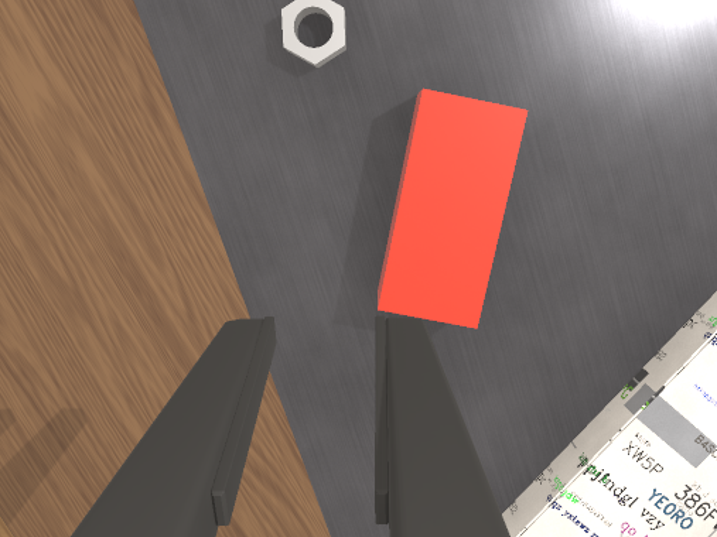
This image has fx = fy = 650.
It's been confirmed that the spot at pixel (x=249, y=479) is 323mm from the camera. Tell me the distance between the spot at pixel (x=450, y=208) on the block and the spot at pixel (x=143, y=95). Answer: 144mm
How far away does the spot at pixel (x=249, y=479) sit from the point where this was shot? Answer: 323mm
